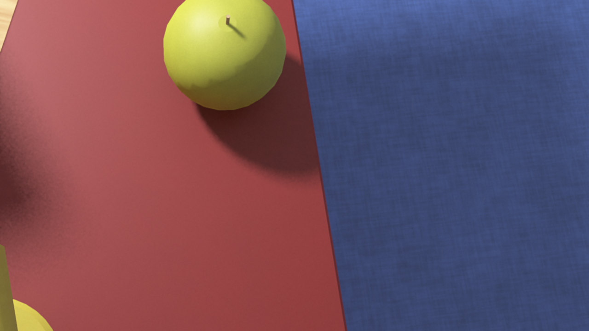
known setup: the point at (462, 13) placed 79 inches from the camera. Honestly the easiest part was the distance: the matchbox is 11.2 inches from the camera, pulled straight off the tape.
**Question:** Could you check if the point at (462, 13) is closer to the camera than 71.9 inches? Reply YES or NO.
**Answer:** NO

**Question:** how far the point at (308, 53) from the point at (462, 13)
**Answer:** I get 12 inches.

